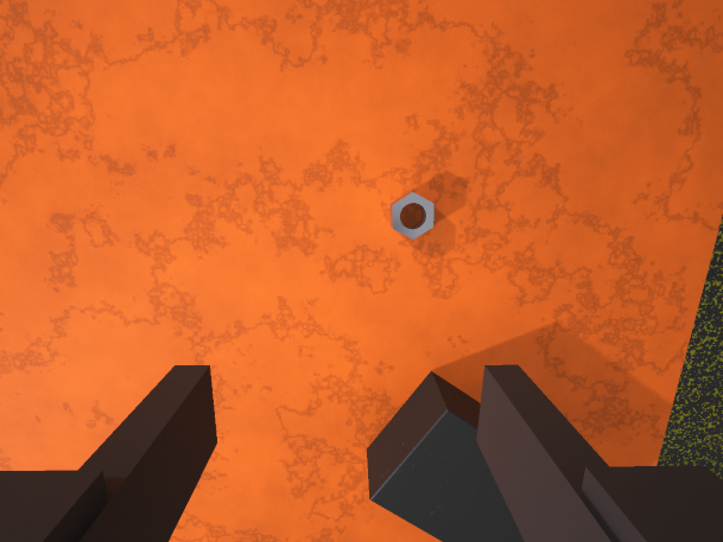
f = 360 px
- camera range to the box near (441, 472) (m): 0.231
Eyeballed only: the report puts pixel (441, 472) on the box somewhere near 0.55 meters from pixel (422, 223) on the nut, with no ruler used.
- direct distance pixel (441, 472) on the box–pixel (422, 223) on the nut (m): 0.158
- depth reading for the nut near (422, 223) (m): 0.231
